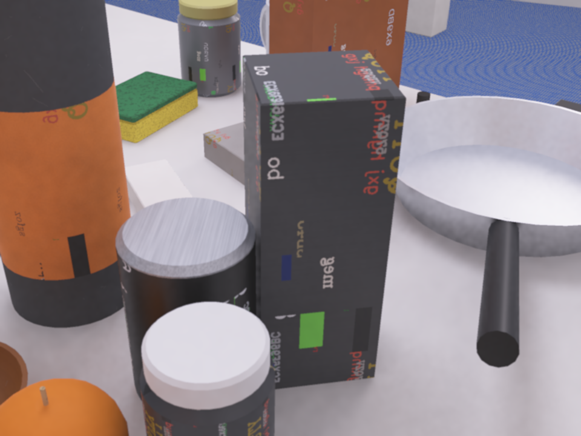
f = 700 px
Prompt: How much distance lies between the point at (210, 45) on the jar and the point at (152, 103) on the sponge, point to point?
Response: 103mm

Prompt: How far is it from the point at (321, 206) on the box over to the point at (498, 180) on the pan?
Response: The distance is about 335mm.

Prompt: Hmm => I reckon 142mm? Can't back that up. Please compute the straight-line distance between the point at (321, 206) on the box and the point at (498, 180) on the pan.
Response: Roughly 335mm in a straight line.

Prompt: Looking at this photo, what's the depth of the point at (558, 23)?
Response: Approximately 3262mm.

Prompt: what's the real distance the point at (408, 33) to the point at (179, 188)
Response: They're about 2697mm apart.

